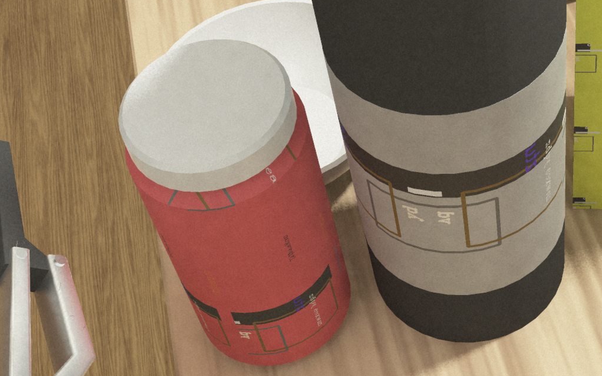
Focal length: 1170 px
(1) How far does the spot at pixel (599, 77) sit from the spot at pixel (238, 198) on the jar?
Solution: about 16 cm
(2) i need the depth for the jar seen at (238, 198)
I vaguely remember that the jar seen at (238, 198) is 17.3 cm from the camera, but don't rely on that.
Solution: about 42.5 cm
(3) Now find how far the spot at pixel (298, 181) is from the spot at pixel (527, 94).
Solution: about 9.4 cm
